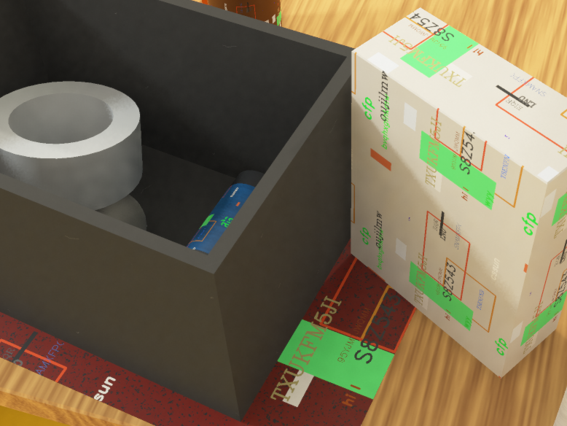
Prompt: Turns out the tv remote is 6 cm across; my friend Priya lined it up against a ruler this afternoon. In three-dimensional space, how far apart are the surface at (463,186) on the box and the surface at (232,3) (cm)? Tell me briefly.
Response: Straight line: 35 cm.

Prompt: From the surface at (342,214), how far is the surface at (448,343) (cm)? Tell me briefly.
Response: ~12 cm

